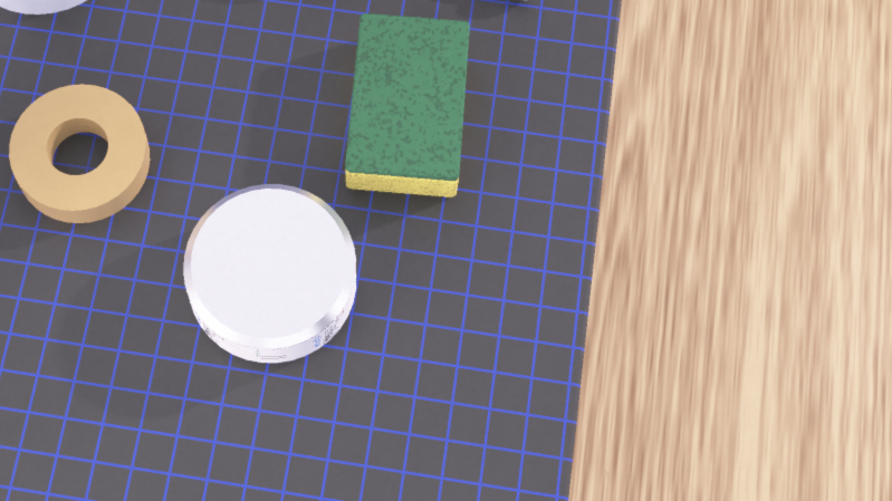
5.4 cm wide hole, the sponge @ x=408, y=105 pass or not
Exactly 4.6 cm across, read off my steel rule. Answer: yes
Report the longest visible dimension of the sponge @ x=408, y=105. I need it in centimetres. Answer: 7.4
